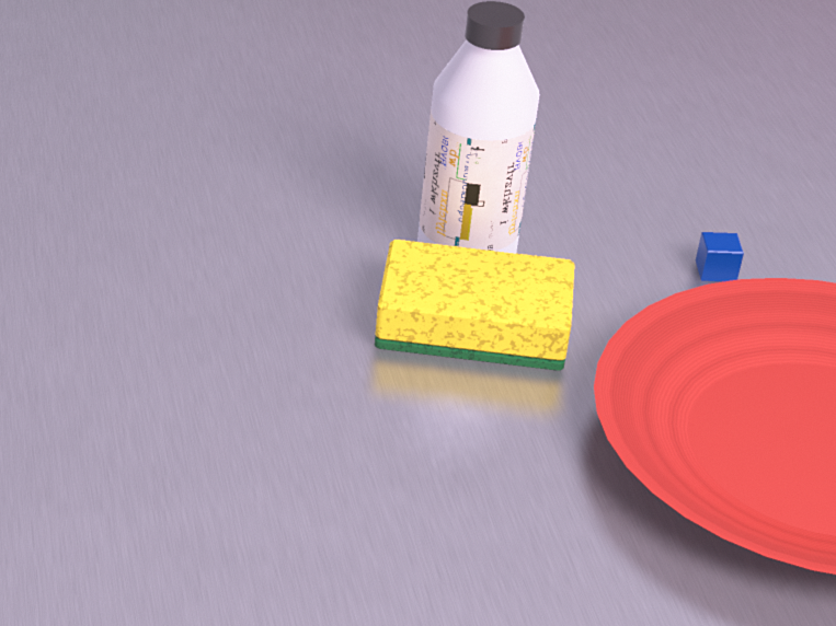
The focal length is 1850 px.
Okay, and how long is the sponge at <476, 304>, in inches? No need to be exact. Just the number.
4
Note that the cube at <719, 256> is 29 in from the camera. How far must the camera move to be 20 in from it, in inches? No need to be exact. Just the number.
9
